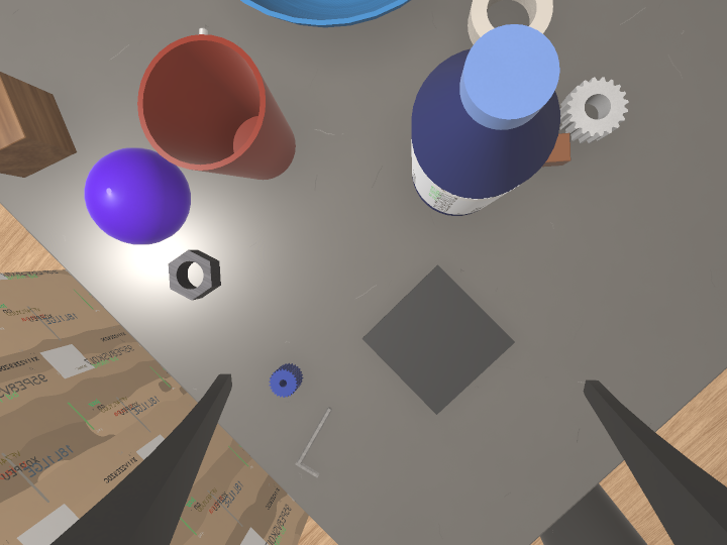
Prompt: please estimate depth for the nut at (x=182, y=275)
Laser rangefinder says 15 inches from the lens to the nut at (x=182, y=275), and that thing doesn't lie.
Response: Depth: 15 inches.

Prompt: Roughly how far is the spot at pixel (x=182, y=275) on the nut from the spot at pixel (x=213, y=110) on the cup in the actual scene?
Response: 5.3 inches

